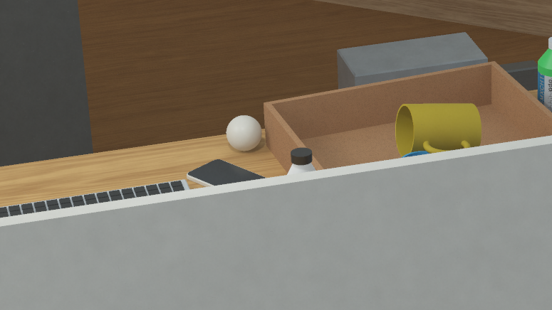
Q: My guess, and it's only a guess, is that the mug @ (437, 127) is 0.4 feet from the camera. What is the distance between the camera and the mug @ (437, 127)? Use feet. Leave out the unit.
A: 9.7
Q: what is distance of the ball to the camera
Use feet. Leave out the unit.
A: 10.2
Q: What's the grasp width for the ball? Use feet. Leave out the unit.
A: 0.2
